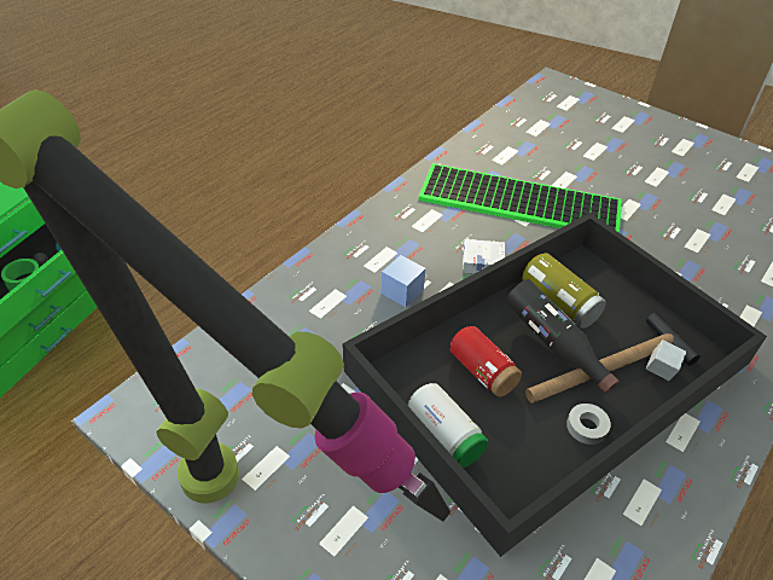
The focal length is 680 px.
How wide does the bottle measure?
0.057 m
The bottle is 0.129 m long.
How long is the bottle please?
0.129 m
